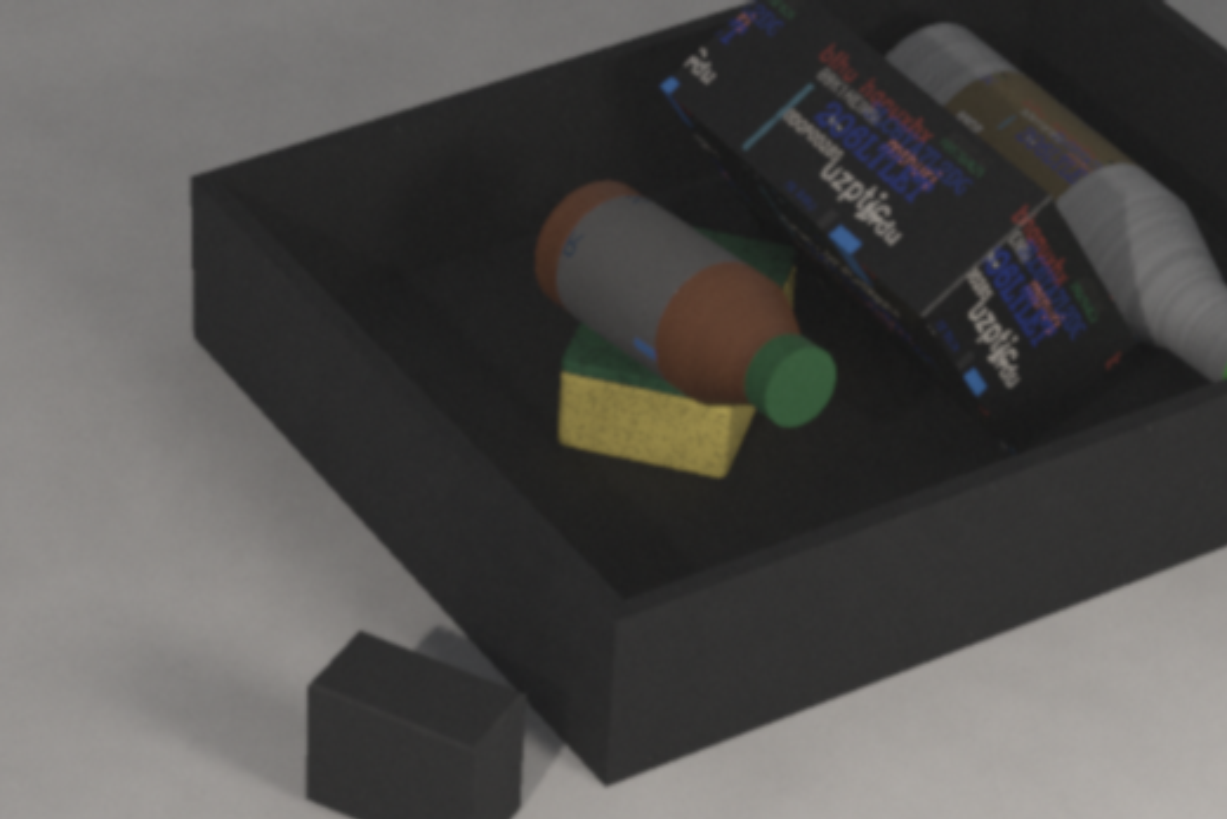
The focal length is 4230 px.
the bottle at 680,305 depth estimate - 1.5 m.
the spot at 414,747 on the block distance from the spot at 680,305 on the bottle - 0.21 m.
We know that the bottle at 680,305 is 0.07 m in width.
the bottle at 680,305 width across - 0.07 m.
